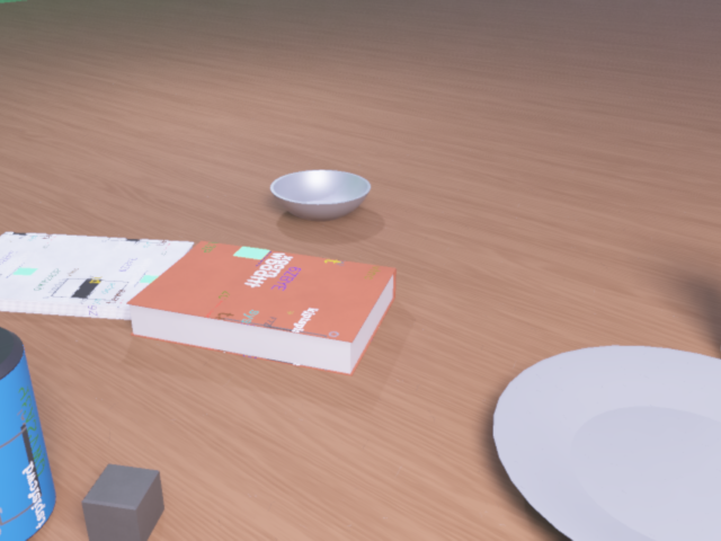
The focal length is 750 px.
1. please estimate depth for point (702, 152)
about 42.1 in
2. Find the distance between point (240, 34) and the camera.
about 78.5 in
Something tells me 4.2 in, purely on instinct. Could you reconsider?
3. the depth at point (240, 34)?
about 78.5 in
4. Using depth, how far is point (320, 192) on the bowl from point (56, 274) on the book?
about 12.7 in
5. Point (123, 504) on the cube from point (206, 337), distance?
about 8.1 in
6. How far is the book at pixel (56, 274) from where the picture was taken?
about 26.7 in
